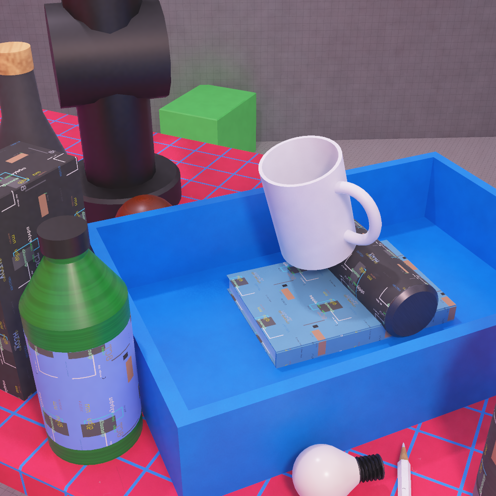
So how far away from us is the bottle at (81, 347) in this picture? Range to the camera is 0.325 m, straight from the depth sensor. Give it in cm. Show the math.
Depth = 32.5 cm (given)
Answer: 32.5 cm
